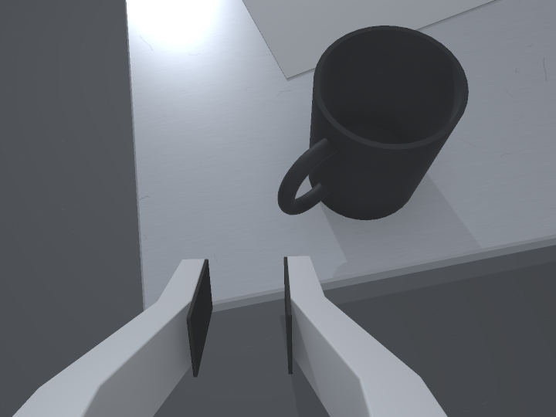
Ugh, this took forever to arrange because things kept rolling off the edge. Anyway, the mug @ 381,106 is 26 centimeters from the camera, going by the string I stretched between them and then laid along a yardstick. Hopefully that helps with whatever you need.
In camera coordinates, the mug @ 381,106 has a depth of 26 centimeters.
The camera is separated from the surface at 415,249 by 24.9 centimeters.
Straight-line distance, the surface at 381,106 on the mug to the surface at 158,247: 16.4 centimeters.
